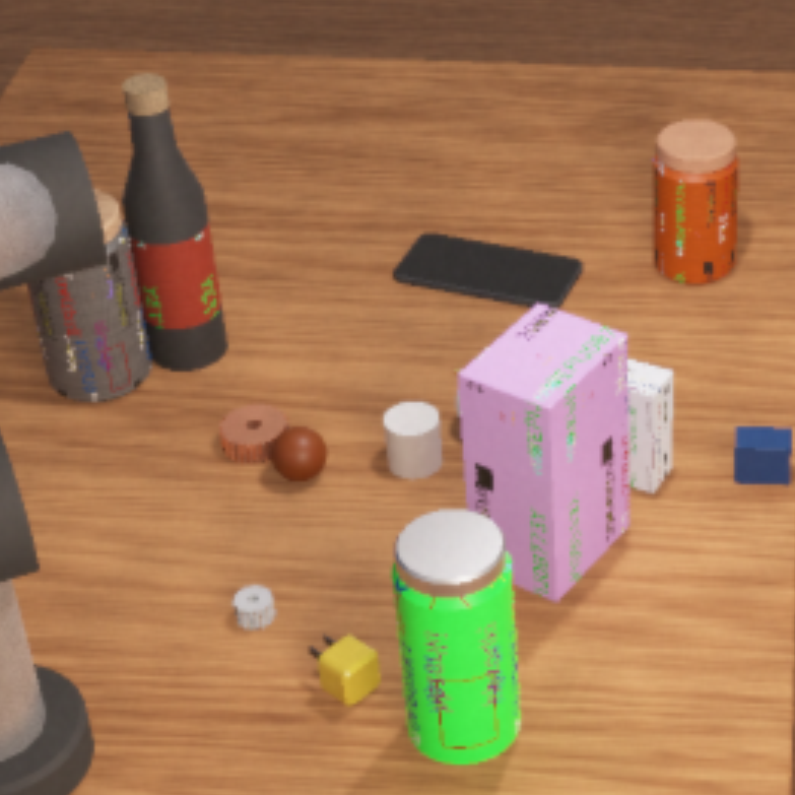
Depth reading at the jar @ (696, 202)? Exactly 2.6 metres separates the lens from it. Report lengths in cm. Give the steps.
Depth = 260.0 cm (from the question)
So the depth is 260.0 cm.
